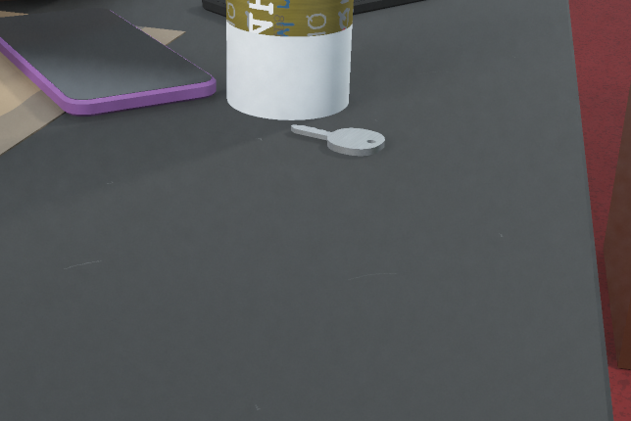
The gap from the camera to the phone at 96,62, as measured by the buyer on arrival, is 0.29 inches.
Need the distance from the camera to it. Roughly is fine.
Roughly 21 inches. The 0.29 inches figure must have the wrong number or unit.
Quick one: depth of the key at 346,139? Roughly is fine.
18 inches
